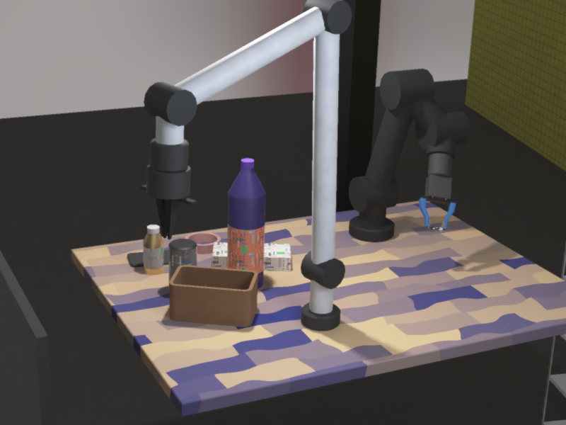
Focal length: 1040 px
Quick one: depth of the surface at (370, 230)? About 2.8 m.
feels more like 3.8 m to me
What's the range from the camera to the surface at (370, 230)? Estimated at 2.8 m.
